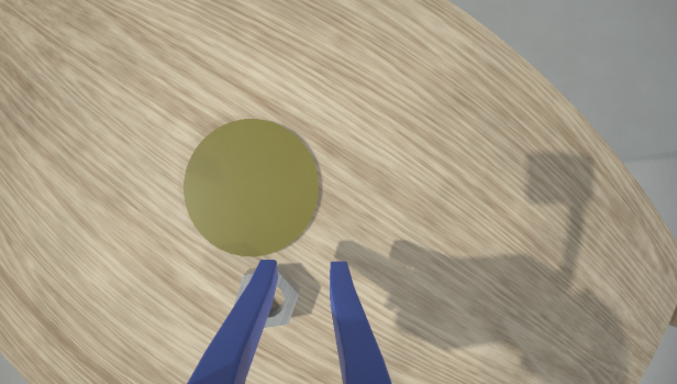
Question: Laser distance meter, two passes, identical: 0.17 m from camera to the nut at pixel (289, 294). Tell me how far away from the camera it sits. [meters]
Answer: 0.17

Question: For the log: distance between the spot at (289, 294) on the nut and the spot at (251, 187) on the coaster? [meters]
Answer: 0.063

